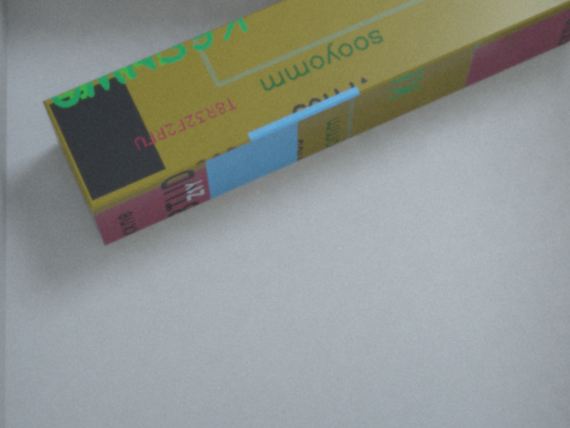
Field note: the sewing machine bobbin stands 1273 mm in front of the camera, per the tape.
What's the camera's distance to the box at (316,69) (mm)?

About 492 mm

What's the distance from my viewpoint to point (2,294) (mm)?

About 495 mm

